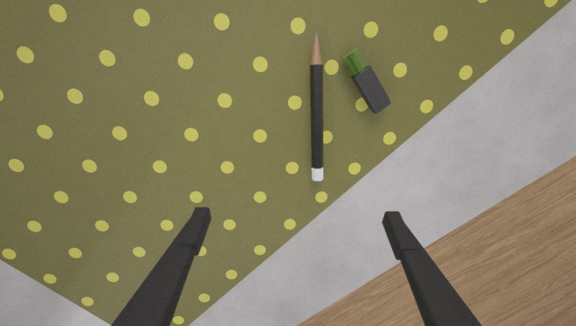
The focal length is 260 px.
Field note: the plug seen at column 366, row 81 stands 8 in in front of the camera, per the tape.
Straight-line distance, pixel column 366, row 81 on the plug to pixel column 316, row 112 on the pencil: 2 in.
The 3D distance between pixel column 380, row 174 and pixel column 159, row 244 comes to 9 in.
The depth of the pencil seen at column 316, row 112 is 8 in.
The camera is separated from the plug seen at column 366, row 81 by 8 in.
